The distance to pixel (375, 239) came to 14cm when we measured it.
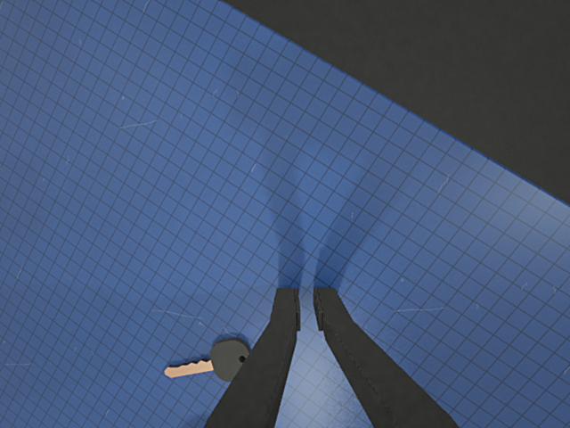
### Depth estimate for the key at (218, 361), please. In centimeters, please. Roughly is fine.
The z-distance from the camera to the key at (218, 361) is 16cm.

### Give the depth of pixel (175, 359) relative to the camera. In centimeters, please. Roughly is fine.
The camera is separated from pixel (175, 359) by 16cm.

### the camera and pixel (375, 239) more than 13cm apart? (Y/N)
Y

